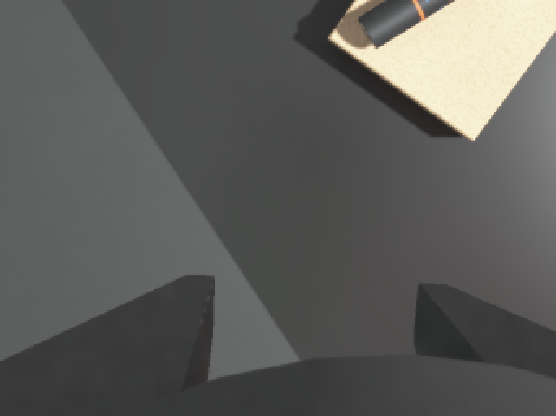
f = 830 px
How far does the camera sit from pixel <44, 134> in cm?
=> ~36 centimeters
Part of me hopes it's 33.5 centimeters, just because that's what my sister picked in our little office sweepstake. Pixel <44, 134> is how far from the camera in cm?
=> ~36 centimeters
